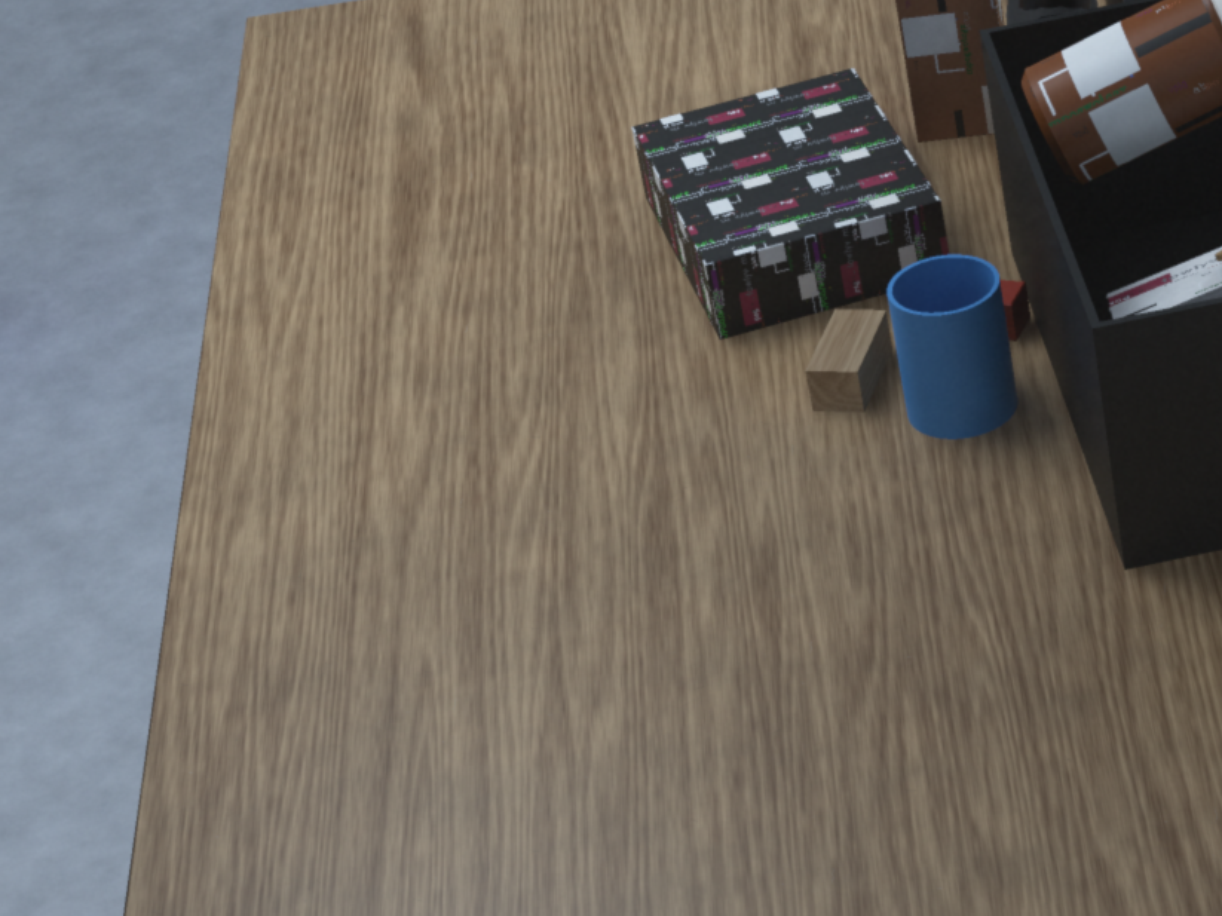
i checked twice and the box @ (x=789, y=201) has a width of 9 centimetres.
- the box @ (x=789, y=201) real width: 9 centimetres
